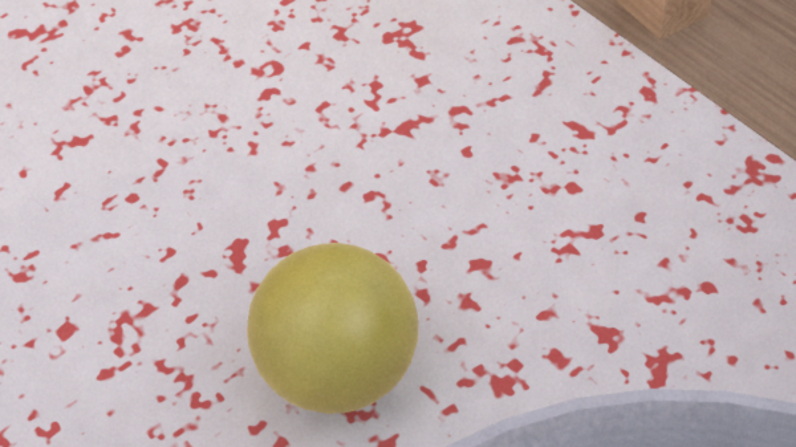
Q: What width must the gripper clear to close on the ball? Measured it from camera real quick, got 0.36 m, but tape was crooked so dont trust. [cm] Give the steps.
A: Distance ≈ 35.8 cm
Edges: (247, 328), (418, 328)
Size in the image = 418 - 247 = 171 px
Focal length ≈ 1110 px
True size = distance × size in the image / focal length = 35.8 × 171 / 1110 = 5.5 cm
